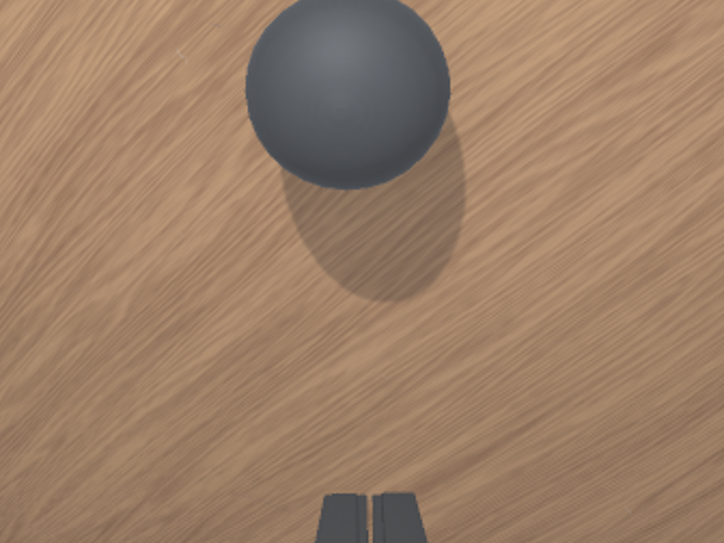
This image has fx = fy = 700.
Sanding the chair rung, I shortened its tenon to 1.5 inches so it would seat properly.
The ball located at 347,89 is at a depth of 7.5 inches.
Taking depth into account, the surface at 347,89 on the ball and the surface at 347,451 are 8 inches apart.
